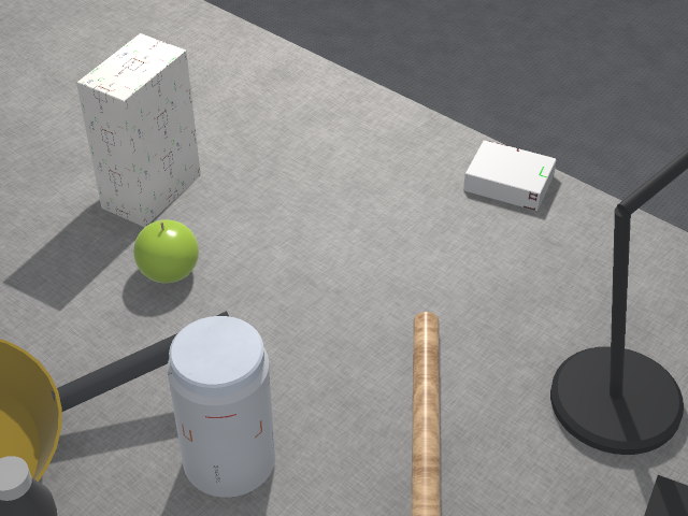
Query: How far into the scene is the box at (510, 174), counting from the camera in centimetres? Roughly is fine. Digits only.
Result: 126
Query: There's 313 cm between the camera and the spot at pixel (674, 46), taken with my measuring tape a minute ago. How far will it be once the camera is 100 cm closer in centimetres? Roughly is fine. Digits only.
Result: 213
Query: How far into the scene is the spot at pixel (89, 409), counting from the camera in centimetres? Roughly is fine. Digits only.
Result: 106
